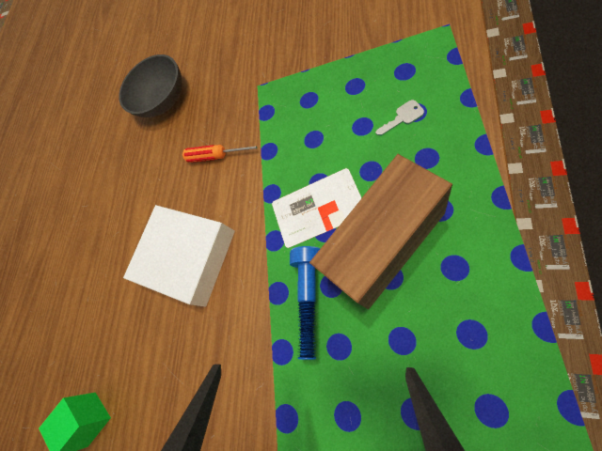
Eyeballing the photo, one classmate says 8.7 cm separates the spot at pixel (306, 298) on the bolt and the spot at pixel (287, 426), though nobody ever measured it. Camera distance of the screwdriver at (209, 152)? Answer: About 37.6 cm
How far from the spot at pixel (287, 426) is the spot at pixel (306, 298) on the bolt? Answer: About 10.7 cm
